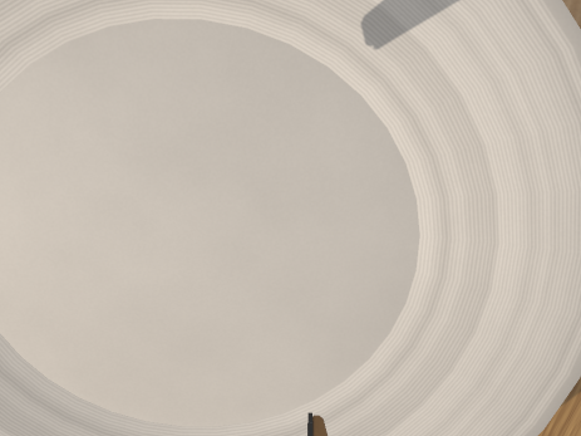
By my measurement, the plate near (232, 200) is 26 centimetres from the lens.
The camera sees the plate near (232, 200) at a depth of 26 centimetres.
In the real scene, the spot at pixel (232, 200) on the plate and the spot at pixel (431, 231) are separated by 7 centimetres, point to point.
